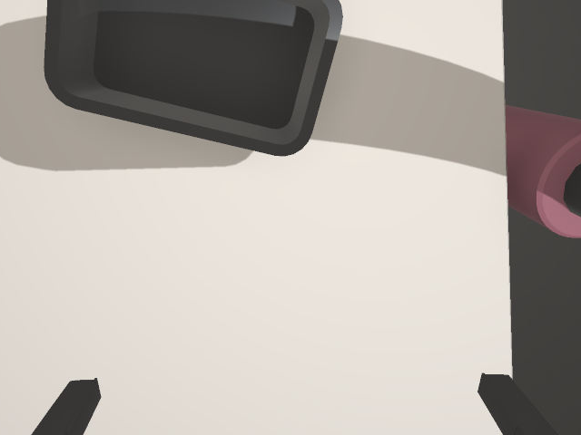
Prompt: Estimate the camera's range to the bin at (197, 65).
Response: Estimated at 28.4 centimetres.

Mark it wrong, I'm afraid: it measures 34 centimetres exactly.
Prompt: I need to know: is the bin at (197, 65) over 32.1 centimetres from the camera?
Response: Yes

